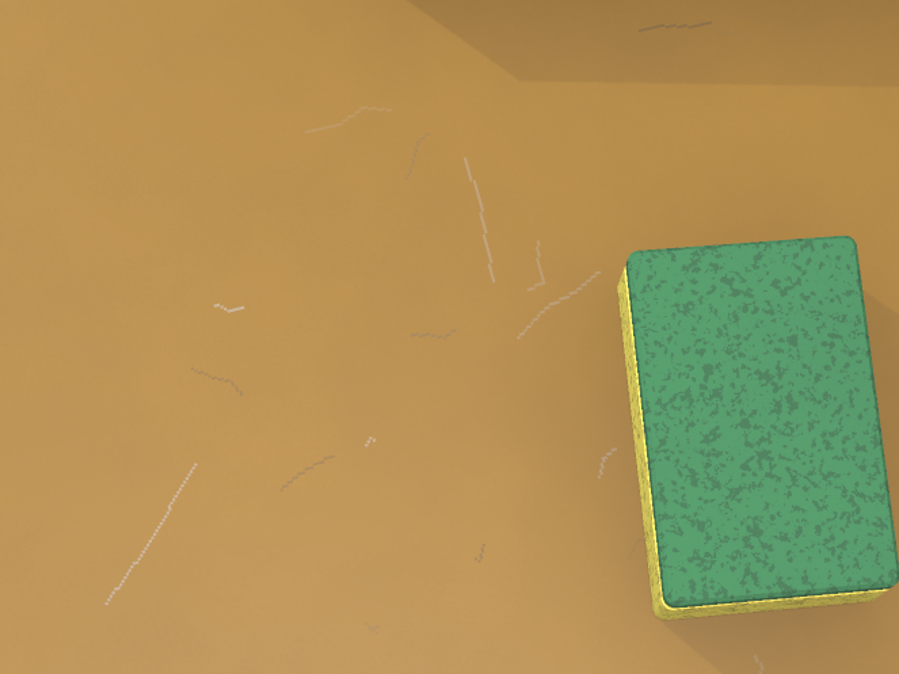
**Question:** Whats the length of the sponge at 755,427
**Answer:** 3.6 inches.

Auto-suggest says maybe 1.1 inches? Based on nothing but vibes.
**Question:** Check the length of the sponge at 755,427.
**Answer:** 3.6 inches.

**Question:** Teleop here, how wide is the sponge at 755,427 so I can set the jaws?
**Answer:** 2.4 inches.

